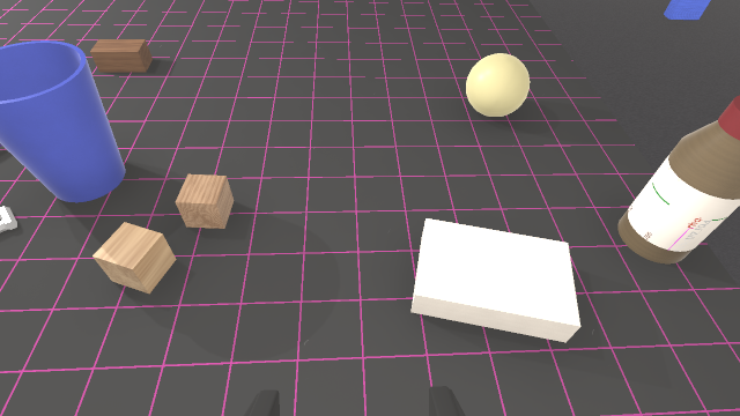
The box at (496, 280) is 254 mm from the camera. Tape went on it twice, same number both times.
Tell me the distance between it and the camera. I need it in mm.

The camera is 254 mm from the box at (496, 280).

